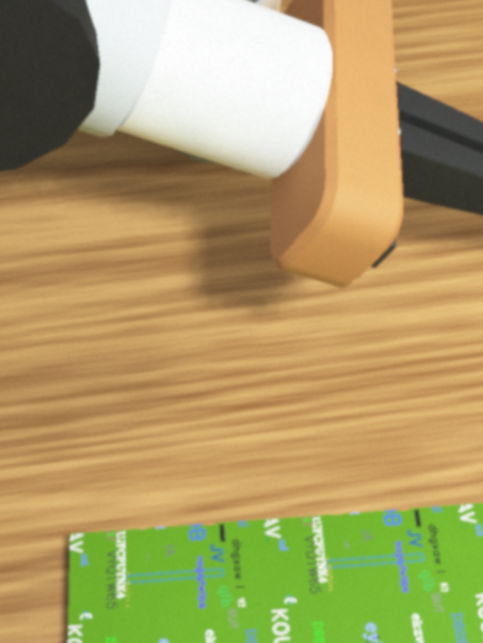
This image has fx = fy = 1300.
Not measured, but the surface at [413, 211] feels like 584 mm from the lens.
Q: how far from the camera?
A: The camera is 686 mm from the surface at [413, 211].
